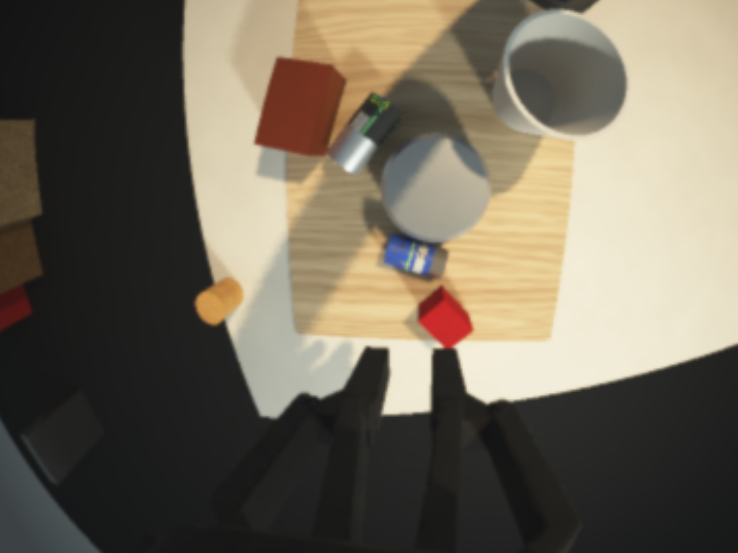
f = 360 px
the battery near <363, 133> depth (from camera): 25.5 cm
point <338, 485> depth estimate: 7.1 cm
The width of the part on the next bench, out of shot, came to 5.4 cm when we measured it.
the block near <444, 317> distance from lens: 28.6 cm
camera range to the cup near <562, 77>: 22.1 cm
